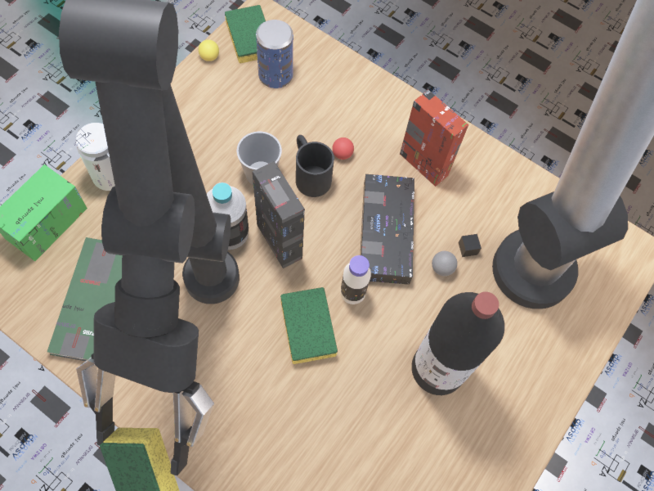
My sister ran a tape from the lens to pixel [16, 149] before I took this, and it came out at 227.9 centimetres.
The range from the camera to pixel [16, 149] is 227.9 centimetres.
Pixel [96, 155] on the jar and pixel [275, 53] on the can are 36 centimetres apart.
